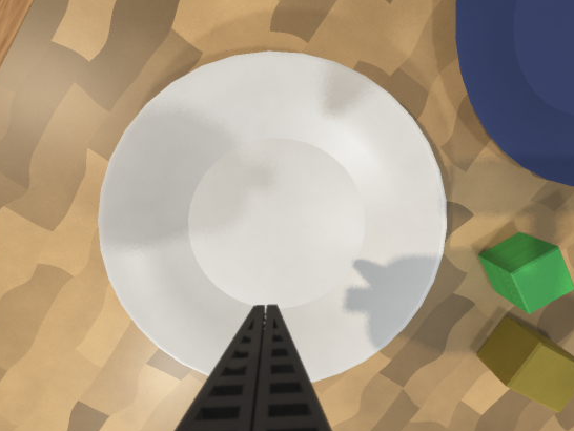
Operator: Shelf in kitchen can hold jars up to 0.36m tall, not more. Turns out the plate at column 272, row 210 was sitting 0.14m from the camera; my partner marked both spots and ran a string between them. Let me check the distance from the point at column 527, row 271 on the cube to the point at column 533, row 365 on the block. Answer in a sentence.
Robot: Taking depth into account, the point at column 527, row 271 on the cube and the point at column 533, row 365 on the block are 0.05m apart.
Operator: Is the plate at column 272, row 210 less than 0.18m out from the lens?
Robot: Yes
